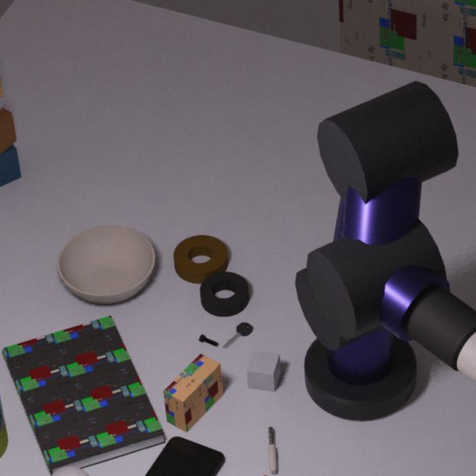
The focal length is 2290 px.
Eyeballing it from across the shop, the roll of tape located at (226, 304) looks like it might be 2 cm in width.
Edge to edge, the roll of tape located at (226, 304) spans 6 cm.
